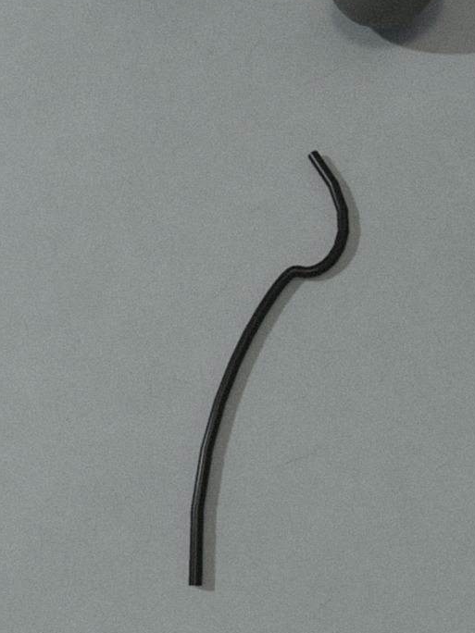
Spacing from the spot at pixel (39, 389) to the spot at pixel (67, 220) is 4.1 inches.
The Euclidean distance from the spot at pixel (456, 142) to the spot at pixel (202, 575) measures 10.6 inches.
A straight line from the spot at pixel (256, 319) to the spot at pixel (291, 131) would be 4.8 inches long.
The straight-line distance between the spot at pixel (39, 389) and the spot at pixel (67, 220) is 4.1 inches.
